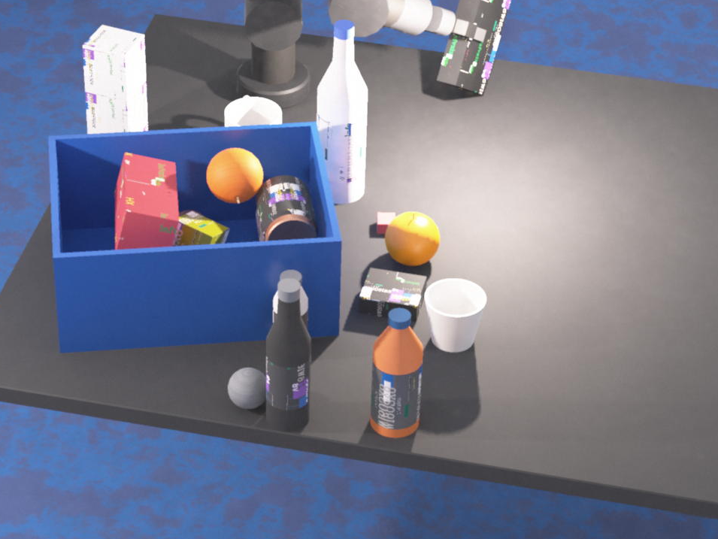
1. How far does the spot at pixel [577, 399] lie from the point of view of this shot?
3.07 m
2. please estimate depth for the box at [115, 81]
3.39 m
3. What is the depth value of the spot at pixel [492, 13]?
3.62 m
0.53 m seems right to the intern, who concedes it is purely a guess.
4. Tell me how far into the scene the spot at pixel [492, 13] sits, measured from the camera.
3.62 m
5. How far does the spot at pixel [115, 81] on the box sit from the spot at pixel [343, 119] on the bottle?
0.37 m
